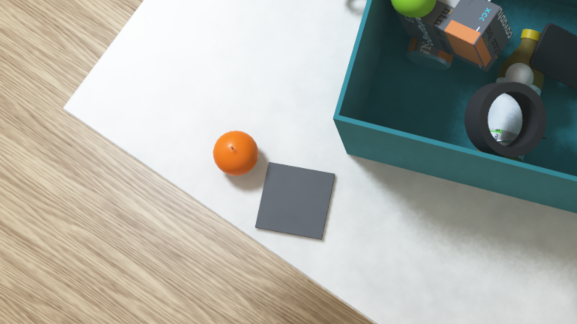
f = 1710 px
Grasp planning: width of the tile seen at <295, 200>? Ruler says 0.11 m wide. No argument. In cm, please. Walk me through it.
True size = 11.0 cm, as given
There's nothing to calculate: the width is 11.0 cm.
